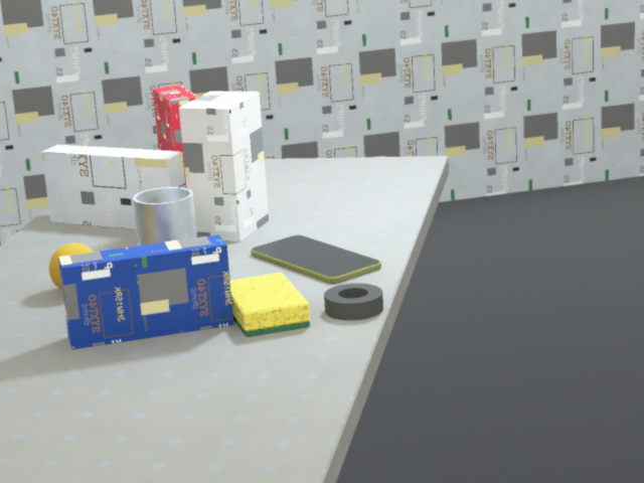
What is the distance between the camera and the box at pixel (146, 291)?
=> 146 centimetres
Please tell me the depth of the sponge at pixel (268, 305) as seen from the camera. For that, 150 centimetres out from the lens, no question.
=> 150 centimetres
